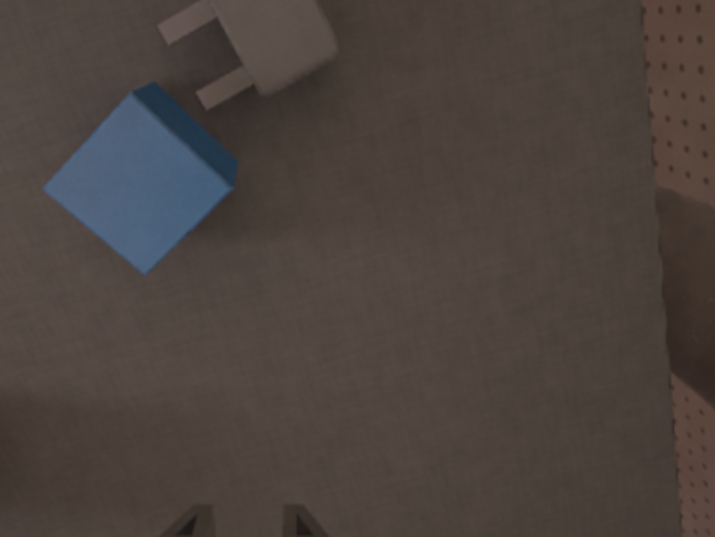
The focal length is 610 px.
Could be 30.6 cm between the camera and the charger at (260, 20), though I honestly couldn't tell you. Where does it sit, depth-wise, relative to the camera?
~16.9 cm
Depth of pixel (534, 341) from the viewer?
~24.8 cm
